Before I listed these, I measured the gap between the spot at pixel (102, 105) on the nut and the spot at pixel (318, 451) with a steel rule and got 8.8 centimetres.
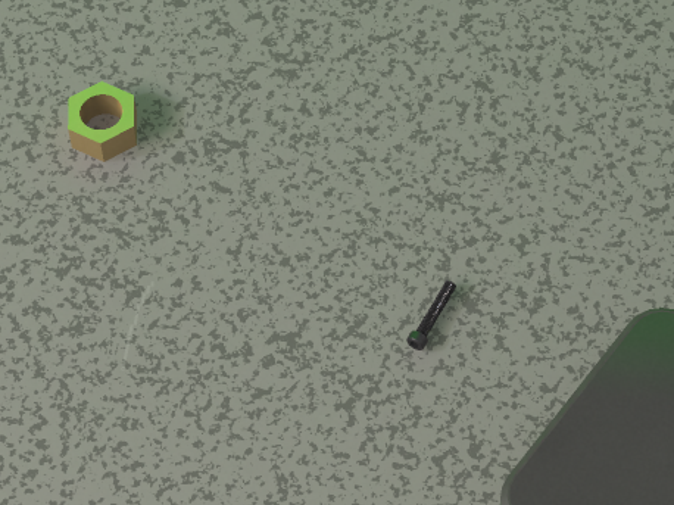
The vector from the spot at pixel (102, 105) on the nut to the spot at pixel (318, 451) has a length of 8.8 centimetres.
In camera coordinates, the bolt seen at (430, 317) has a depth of 50.6 centimetres.
